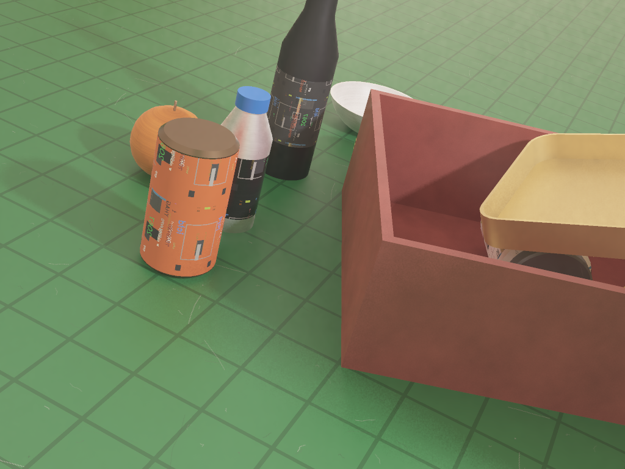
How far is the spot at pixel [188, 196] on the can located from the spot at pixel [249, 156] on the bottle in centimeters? 10.3 cm
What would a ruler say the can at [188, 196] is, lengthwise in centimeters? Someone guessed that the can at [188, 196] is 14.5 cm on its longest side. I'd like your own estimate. 13.3 cm
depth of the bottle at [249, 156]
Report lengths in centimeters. 75.6 cm
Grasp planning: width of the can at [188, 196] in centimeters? 6.4 cm
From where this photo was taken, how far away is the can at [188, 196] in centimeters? 67.1 cm
